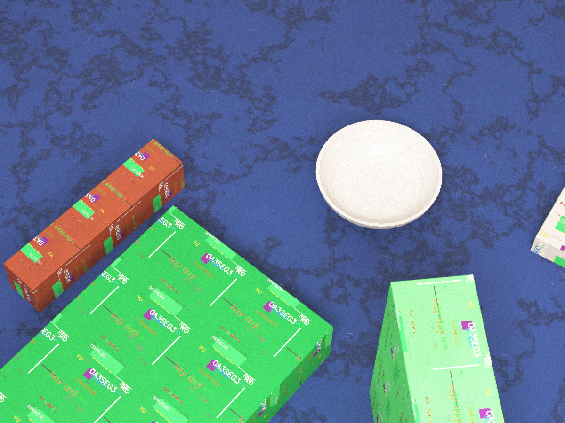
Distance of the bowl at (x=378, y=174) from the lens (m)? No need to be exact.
1.22 m
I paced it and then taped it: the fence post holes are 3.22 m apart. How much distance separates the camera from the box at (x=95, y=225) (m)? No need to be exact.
1.13 m
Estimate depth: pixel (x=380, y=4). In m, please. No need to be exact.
1.33 m
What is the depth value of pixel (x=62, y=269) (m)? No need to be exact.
1.12 m
